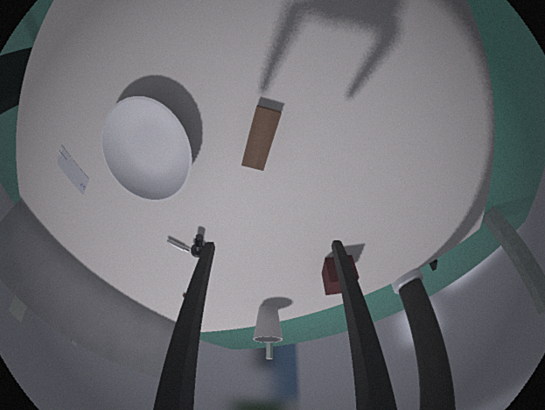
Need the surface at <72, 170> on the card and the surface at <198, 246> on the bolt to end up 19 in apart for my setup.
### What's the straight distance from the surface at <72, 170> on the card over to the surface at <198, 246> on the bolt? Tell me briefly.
My estimate is 10.5 in.

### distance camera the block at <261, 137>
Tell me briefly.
Approximately 7 in.

